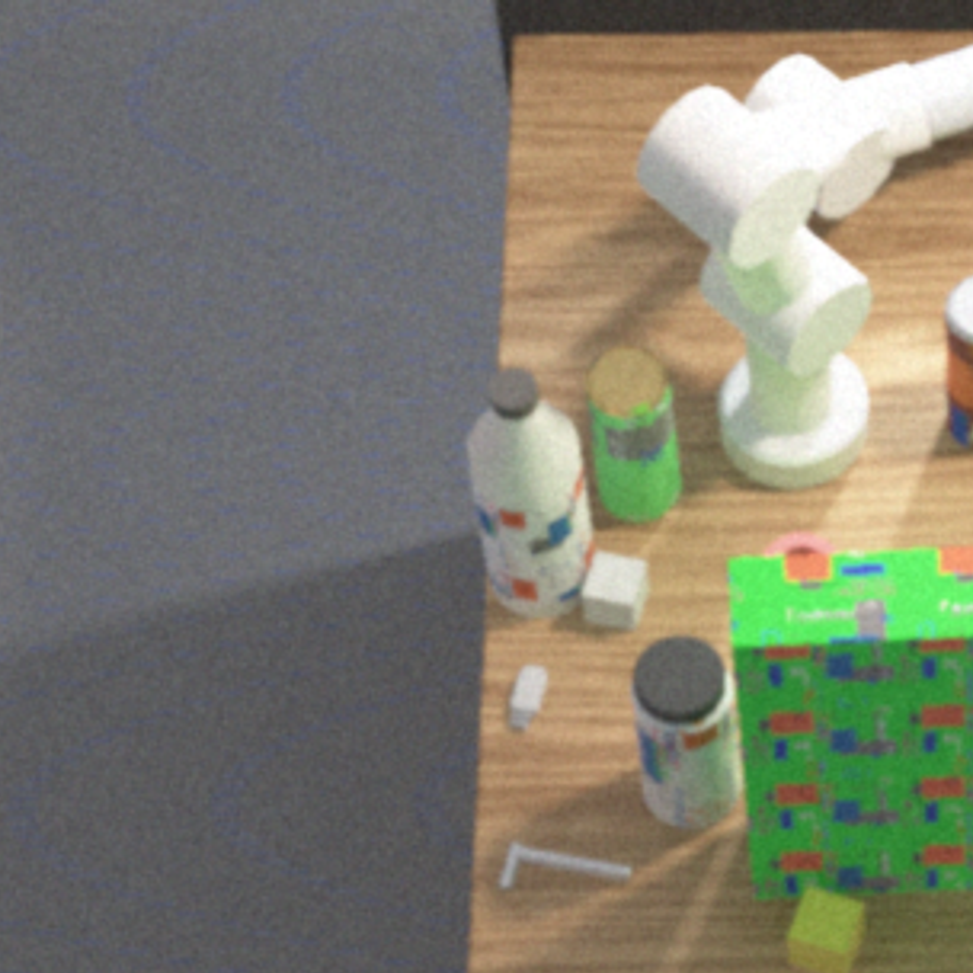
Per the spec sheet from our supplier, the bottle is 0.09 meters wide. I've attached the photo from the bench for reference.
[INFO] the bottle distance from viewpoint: 3.65 meters.
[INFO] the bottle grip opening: 0.09 meters.
